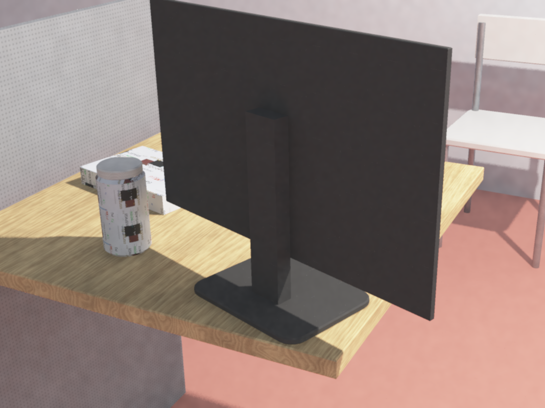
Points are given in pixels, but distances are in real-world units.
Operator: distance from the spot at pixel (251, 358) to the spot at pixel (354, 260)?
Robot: around 150.6 cm
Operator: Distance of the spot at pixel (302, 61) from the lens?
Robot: around 96.7 cm
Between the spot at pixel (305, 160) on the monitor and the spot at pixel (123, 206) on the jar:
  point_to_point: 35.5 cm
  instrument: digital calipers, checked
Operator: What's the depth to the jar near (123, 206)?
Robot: around 123.3 cm
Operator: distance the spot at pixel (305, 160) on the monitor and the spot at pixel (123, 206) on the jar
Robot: 35.5 cm
